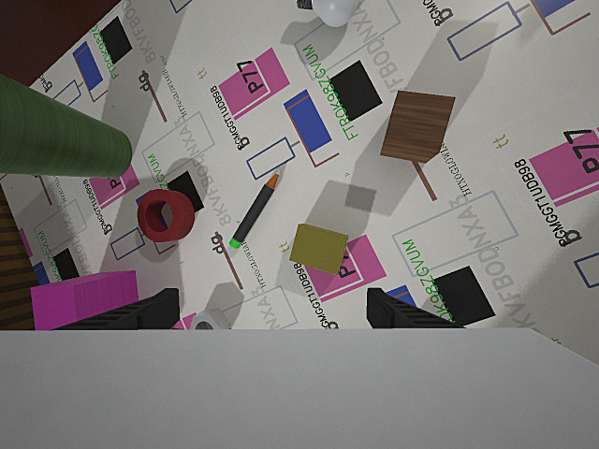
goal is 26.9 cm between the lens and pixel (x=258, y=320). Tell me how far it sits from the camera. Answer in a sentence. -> The z-distance from the camera to pixel (x=258, y=320) is 23.4 cm.
